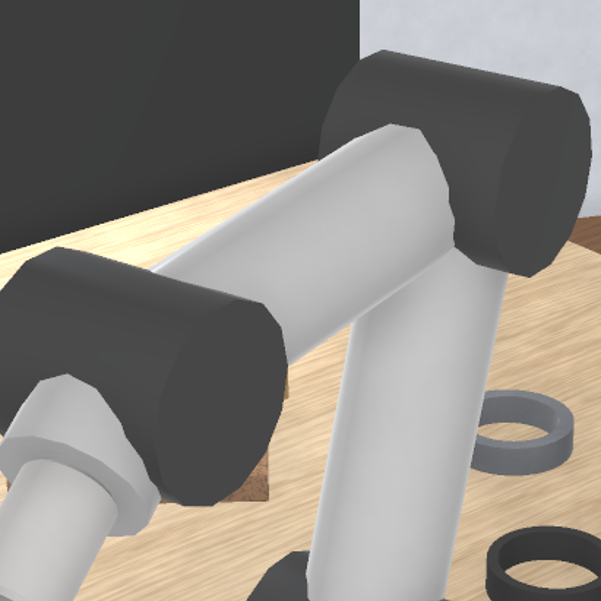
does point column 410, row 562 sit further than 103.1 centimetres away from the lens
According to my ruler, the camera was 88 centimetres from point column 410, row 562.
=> no
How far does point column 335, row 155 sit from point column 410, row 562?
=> It comes to 17.5 centimetres.
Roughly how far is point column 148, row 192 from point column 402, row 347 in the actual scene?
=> 76.1 centimetres
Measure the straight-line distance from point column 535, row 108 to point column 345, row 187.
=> 8.3 centimetres
